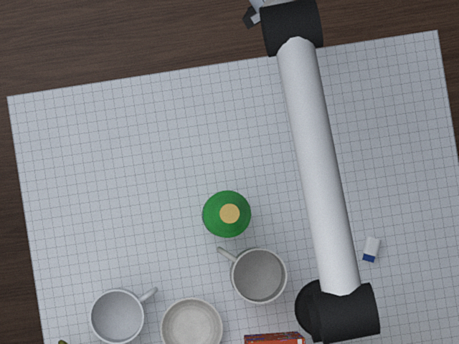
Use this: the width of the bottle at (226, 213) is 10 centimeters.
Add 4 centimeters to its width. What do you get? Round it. 14 centimeters
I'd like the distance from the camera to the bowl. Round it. roughly 369 centimeters
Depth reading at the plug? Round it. roughly 367 centimeters
